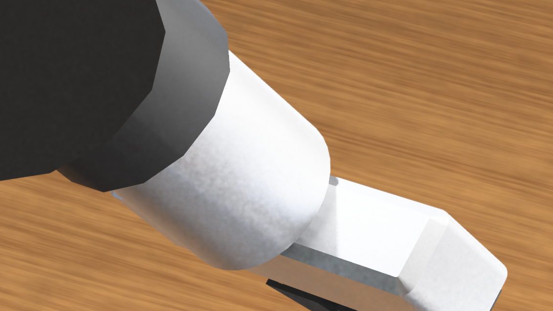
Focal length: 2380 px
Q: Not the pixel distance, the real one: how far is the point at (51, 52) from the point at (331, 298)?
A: ~163 millimetres
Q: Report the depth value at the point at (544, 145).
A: ~2923 millimetres
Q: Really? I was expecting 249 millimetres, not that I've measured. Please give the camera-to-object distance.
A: ~2923 millimetres
